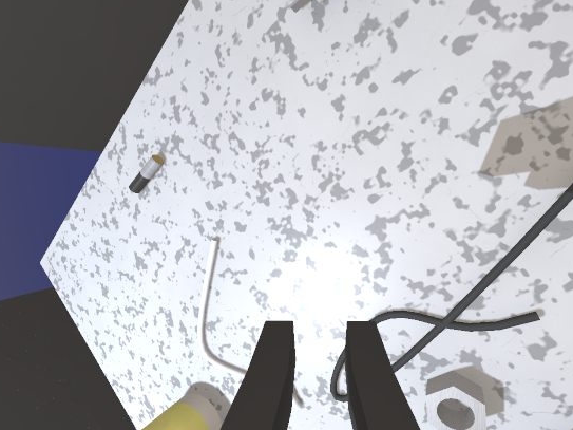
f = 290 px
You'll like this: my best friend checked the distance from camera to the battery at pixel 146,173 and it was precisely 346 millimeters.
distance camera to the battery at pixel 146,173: 346 millimeters
